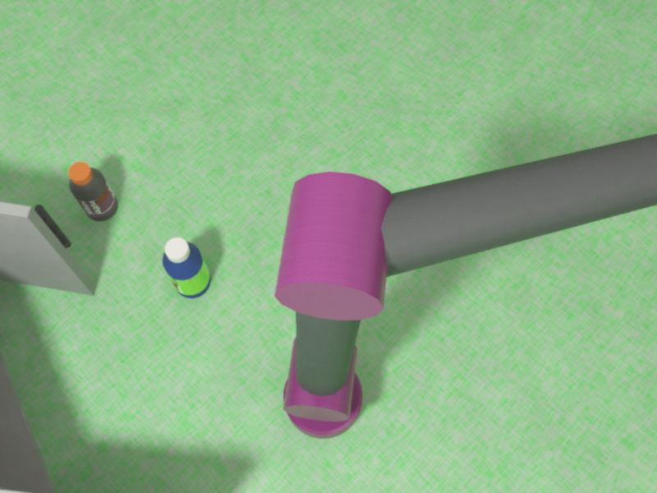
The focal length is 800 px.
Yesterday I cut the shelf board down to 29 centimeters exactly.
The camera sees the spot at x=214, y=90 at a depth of 129 centimeters.
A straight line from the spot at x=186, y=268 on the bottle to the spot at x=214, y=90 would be 36 centimeters long.
